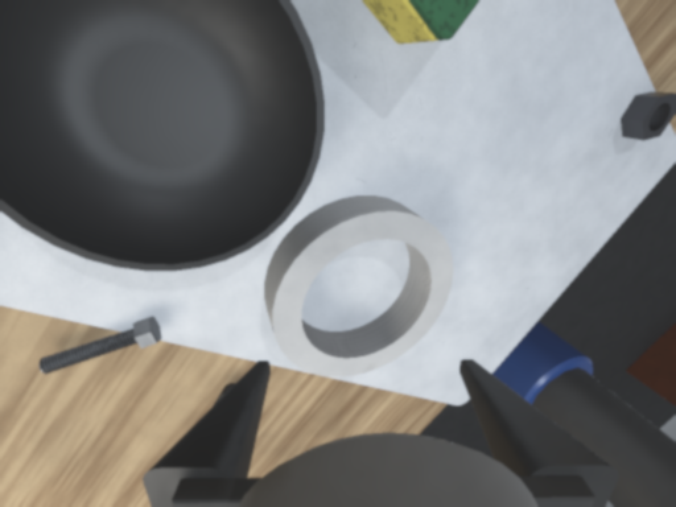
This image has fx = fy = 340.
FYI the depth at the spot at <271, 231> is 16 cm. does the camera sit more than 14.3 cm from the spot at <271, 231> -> Yes.
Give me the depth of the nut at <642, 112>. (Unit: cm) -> 24.3 cm.
